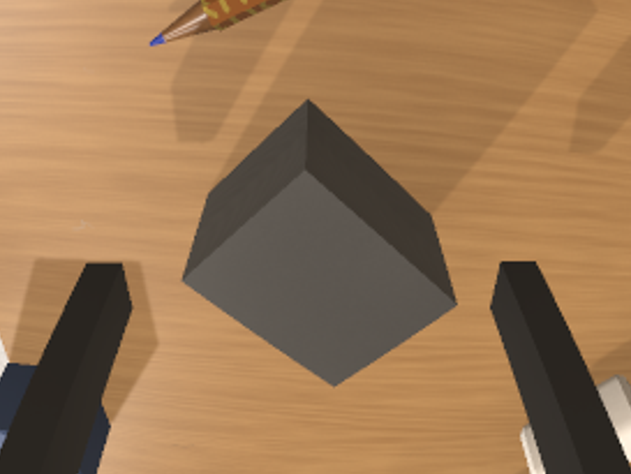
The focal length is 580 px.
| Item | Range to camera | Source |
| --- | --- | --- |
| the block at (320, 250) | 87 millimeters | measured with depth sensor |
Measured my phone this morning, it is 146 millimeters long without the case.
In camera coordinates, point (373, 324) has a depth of 96 millimeters.
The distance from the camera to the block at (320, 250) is 87 millimeters.
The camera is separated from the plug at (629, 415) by 131 millimeters.
